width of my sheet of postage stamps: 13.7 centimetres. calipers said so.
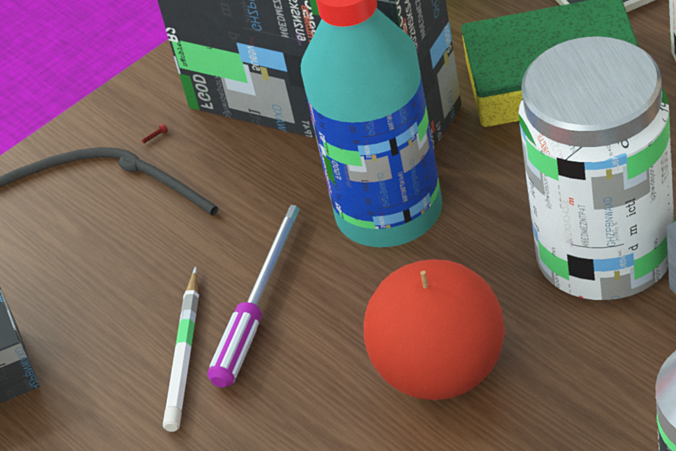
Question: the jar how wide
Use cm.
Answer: Approximately 7.3 centimetres.

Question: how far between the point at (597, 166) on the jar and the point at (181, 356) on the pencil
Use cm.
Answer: Approximately 24.6 centimetres.

